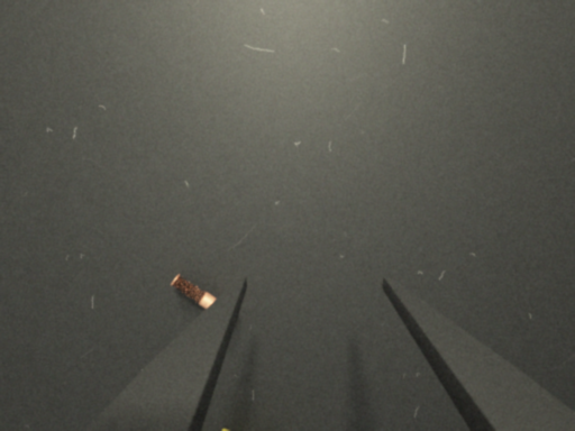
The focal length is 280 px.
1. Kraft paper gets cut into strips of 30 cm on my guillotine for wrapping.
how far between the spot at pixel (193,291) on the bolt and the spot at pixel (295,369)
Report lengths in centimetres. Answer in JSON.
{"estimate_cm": 10.5}
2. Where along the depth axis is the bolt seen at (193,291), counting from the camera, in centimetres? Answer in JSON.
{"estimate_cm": 20}
